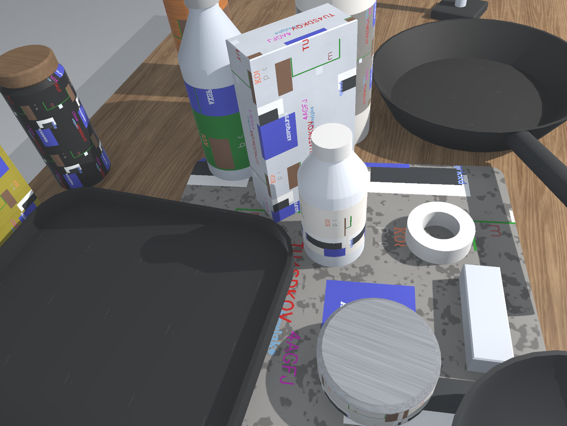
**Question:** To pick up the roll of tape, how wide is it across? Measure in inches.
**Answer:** About 2.2 inches

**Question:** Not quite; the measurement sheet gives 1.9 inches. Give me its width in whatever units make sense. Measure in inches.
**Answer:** 1.9 inches

